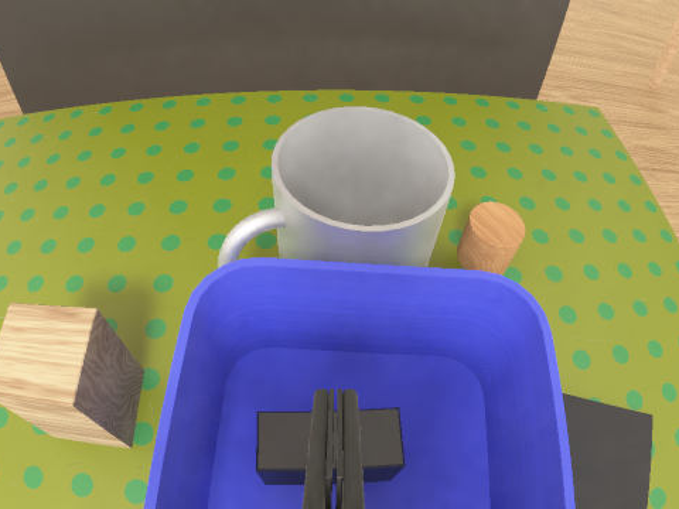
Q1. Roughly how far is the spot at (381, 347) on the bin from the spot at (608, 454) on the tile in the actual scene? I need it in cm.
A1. About 16 cm.

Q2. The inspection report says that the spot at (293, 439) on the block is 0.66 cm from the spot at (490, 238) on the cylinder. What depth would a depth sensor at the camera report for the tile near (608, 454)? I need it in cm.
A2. It's about 23.6 cm away.

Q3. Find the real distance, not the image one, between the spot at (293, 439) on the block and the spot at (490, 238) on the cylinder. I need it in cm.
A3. 0.66 cm can't be right. It looks like about 17.4 cm.

